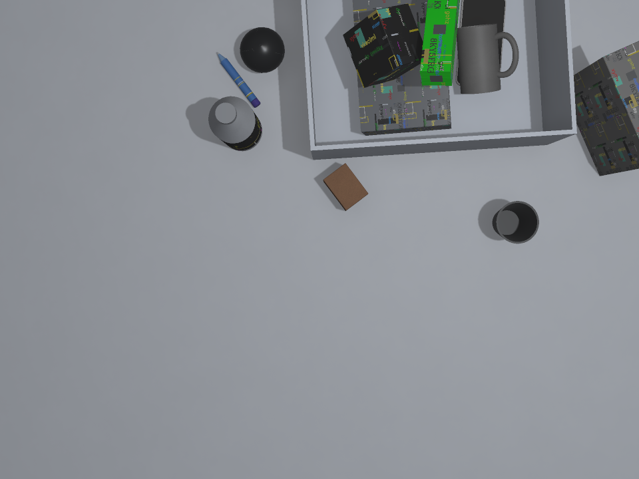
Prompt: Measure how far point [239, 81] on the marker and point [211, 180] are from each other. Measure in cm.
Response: approx. 17.4 centimetres

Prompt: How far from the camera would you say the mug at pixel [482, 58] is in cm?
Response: approx. 130.6 centimetres

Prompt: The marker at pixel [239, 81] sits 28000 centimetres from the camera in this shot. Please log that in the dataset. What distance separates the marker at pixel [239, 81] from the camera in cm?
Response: It looks closer to 138.1 centimetres, so I'd double-check that 28000 centimetres.

